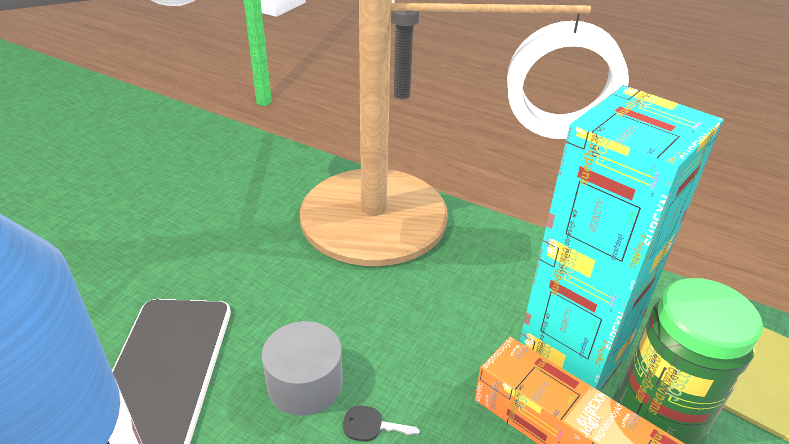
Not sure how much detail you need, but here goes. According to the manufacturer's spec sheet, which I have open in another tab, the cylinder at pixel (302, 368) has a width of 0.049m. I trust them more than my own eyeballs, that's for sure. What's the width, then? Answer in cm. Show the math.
Real size ≈ 4.9 cm (your figure)
No estimate is needed, so the answer is 4.9 cm.
